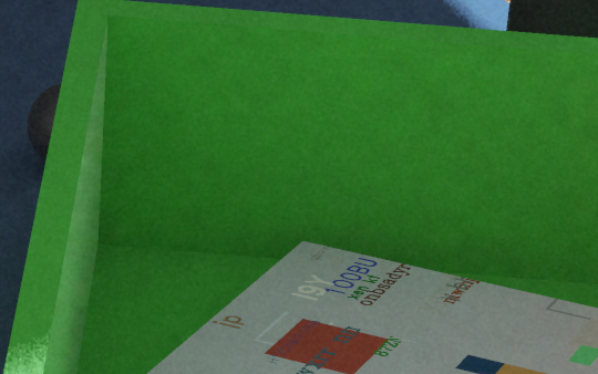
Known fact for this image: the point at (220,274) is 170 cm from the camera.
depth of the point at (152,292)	168 cm.
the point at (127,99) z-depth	166 cm.
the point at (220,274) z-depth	170 cm.
